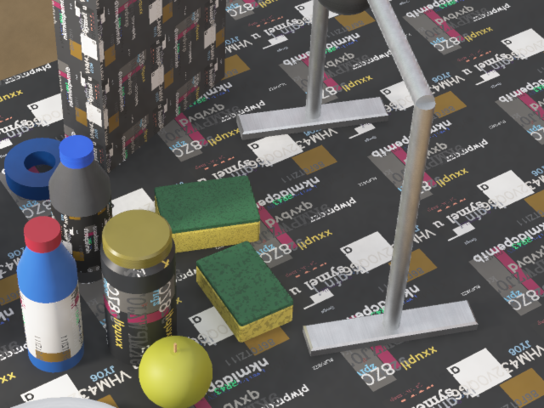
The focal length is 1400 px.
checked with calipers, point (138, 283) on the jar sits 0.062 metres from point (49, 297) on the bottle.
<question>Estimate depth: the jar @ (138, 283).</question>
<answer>around 0.951 metres</answer>
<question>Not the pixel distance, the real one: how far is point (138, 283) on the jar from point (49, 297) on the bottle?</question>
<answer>0.062 metres</answer>
